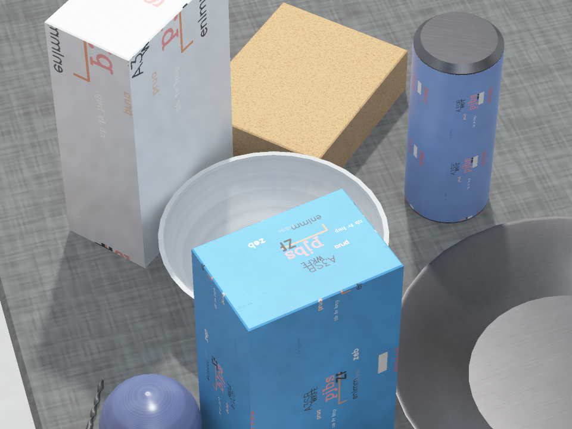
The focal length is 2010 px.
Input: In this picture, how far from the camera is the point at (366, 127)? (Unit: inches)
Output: 50.7 inches
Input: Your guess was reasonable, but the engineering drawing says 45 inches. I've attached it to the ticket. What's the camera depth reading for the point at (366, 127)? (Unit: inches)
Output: 45 inches
